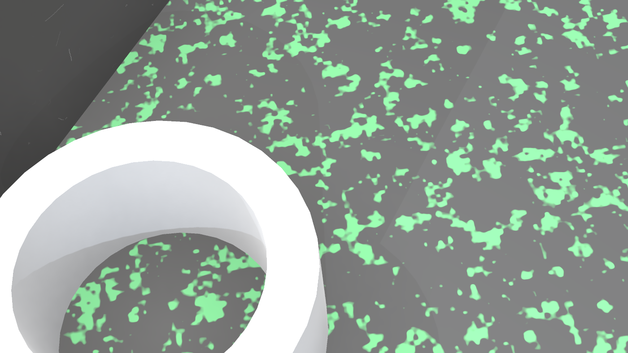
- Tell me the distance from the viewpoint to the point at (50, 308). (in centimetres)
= 31.7
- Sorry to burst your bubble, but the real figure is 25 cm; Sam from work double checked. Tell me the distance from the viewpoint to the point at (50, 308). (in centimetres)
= 25
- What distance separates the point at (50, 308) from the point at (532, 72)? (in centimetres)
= 15.7
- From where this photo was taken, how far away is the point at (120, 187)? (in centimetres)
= 24.8
